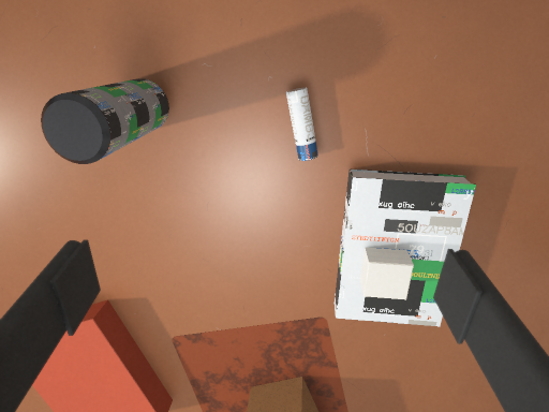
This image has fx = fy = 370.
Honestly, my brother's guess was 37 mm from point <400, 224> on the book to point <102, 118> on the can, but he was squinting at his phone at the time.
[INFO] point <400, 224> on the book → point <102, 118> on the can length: 297 mm
